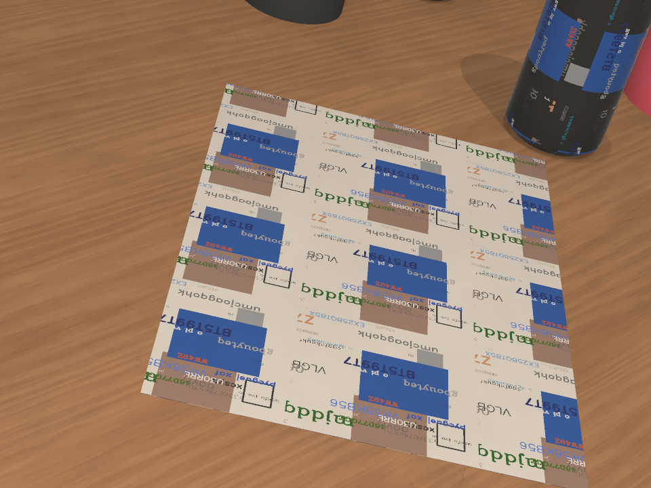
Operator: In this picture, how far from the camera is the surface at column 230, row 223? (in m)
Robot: 0.71 metres
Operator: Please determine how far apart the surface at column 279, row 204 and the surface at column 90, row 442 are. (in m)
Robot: 0.221 metres
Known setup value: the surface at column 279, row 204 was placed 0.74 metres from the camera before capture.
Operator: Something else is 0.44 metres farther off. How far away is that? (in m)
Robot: 1.18 metres
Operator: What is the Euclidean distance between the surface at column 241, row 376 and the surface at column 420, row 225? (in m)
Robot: 0.184 metres
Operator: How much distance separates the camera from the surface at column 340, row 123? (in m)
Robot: 0.829 metres
